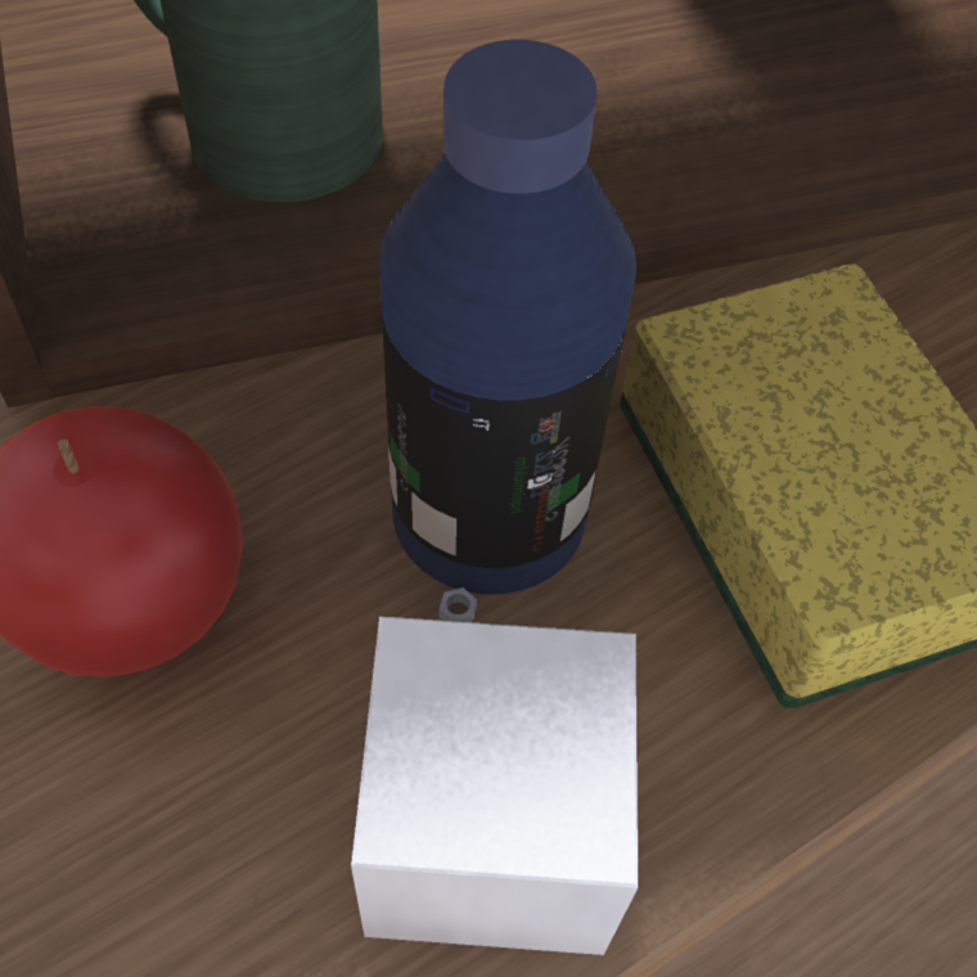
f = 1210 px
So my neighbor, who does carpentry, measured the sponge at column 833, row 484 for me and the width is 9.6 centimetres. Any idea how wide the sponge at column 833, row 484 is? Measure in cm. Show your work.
Real span ≈ 9.6 cm (as stated)
So the width is 9.6 cm.
